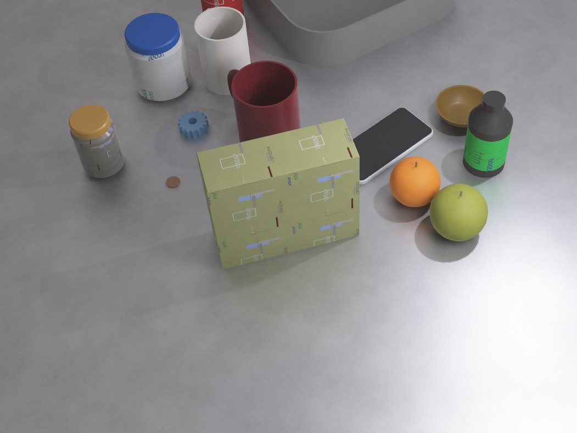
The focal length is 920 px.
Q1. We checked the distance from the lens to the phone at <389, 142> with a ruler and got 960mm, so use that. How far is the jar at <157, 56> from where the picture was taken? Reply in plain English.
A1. The camera depth at the jar at <157, 56> is 970mm.

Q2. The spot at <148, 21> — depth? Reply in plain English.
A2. The spot at <148, 21> has a depth from the camera of 986mm.

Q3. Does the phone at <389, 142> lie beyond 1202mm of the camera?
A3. no

